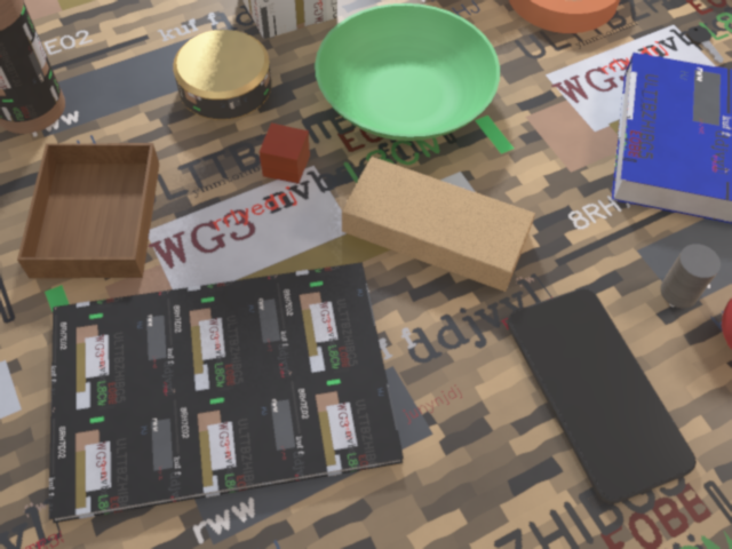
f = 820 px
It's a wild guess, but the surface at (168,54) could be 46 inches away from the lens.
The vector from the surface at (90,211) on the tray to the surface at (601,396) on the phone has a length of 16.9 inches.
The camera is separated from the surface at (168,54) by 30.6 inches.
